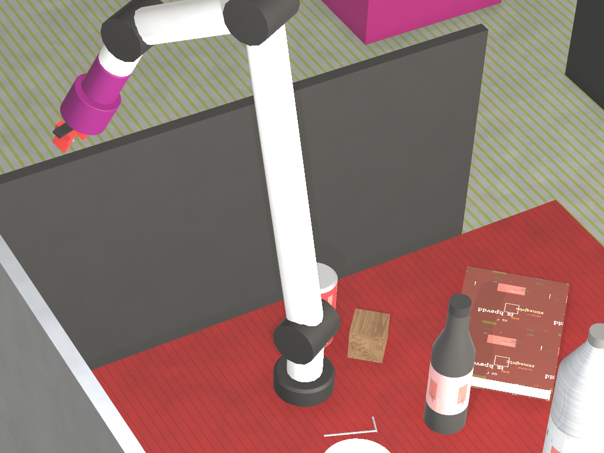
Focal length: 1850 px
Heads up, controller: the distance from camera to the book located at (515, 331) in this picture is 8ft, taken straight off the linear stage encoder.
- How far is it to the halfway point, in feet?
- 4ft
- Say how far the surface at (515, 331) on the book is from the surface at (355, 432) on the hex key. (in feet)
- 0.9ft
